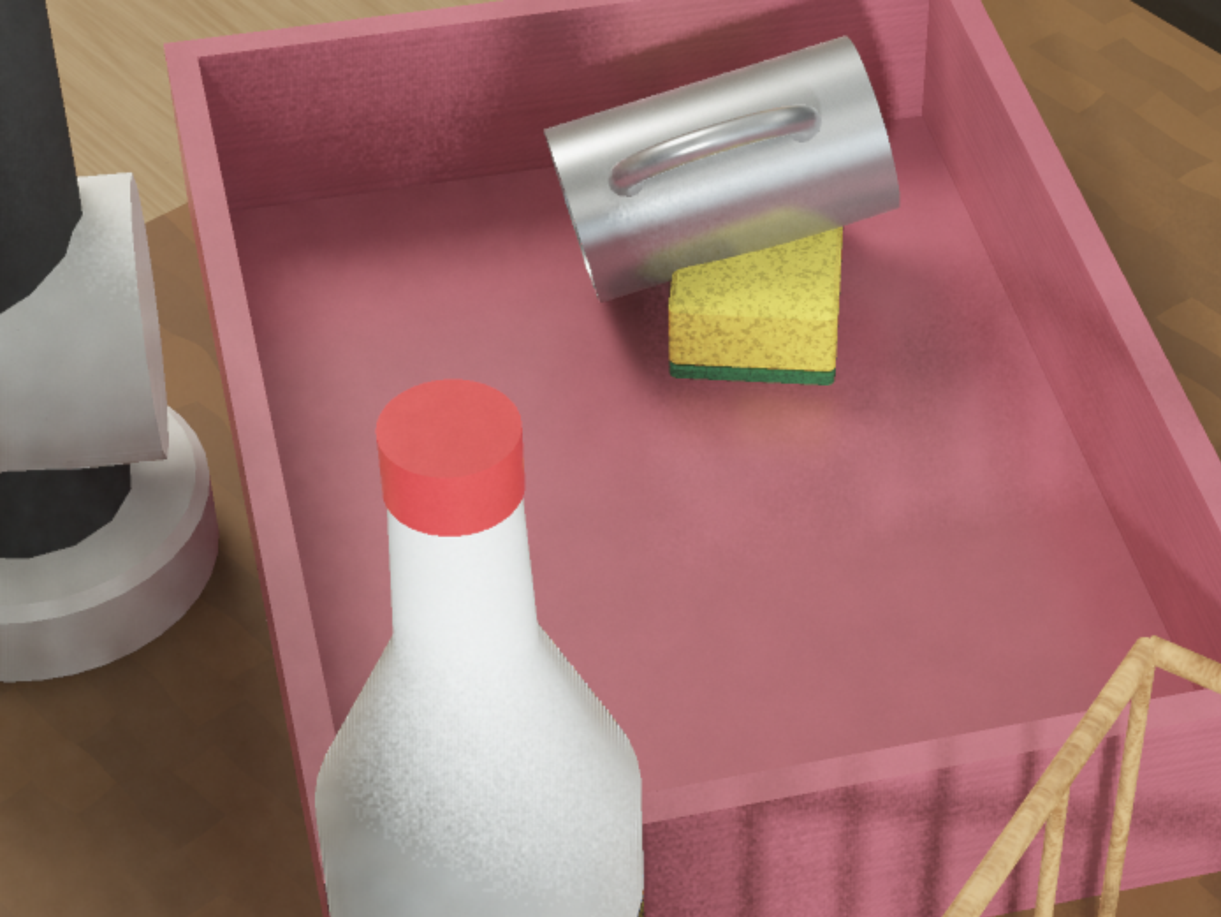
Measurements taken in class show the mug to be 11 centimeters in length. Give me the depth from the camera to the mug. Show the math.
Real span = 11.0 cm (given)
Edges: (570, 217), (880, 119)
Span in pixels = sqrt((880 - 570)^2 + (217 - 119)^2) = 325 px
Focal length ≈ 2980 px
Depth = focal length * real span / span in pixels = 2980 * 11.0 / 325 = 100.9 cm
